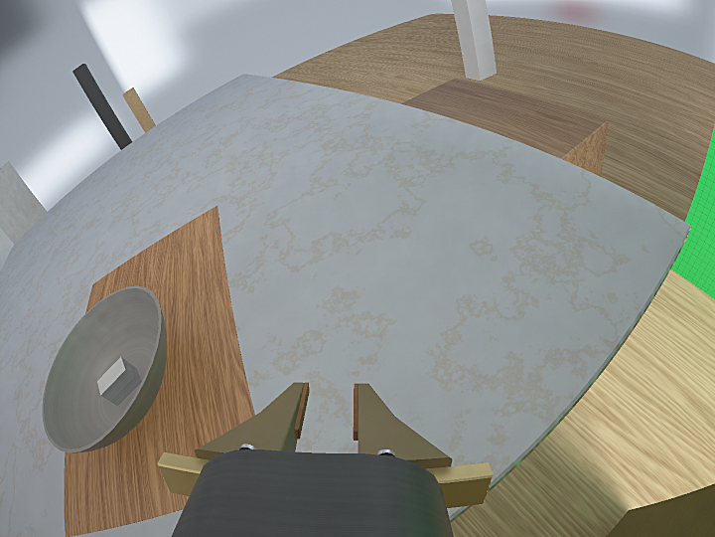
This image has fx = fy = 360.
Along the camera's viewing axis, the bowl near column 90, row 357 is 11.5 inches out.
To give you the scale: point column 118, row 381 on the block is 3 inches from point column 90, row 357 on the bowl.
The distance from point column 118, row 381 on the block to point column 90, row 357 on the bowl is 3 inches.
